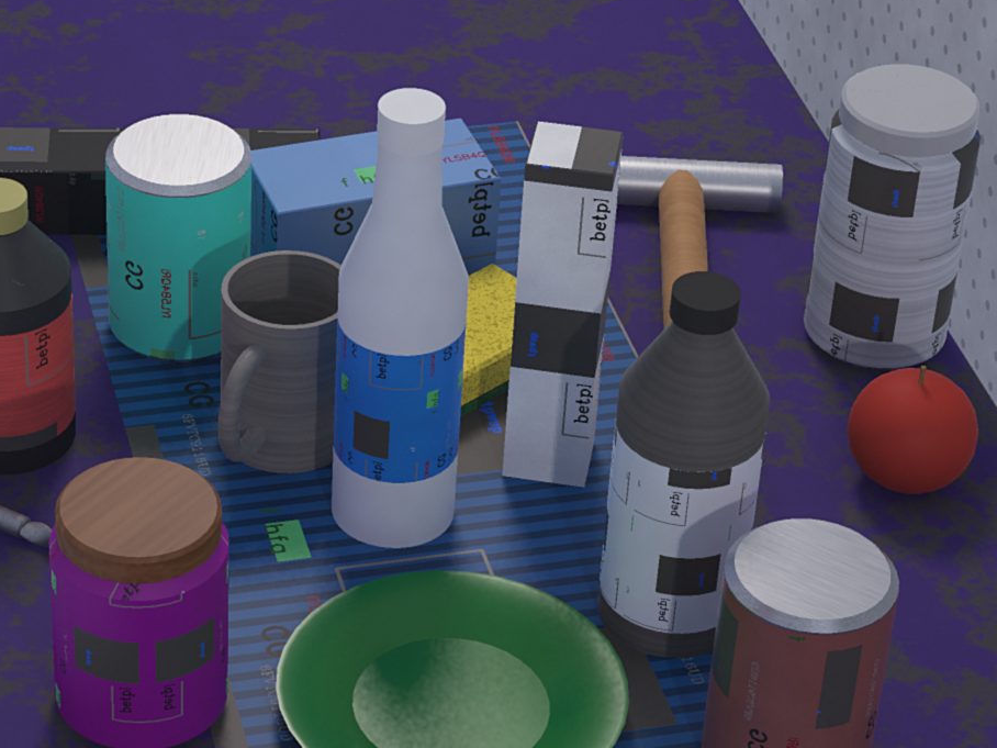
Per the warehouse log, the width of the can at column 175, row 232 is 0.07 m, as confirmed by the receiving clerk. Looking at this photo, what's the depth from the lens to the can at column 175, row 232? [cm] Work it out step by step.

True span = 7.0 cm (your figure)
Edges: (108, 238), (249, 238)
Apparent span = 249 - 108 = 141 px
Focal length ~ 3130 px
Distance from the camera = focal length * true span / apparent span = 3130 * 7.0 / 141 = 155.4 cm
